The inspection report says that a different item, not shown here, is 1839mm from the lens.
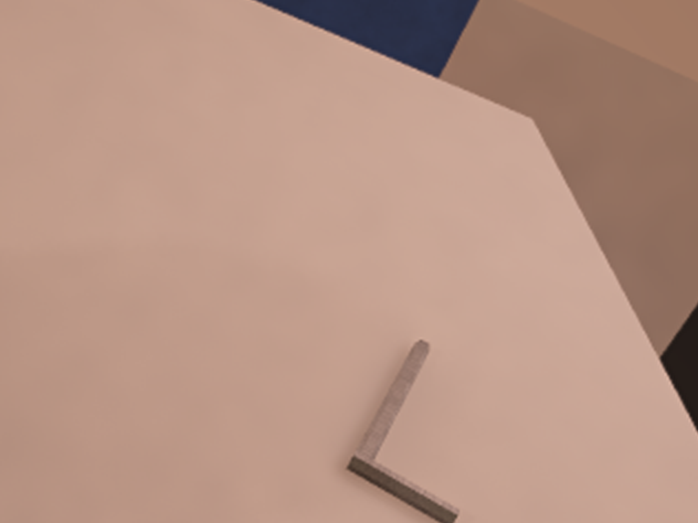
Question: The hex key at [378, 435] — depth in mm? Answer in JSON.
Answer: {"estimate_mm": 259}

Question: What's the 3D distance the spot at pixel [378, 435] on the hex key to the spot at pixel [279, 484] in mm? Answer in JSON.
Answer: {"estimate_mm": 33}

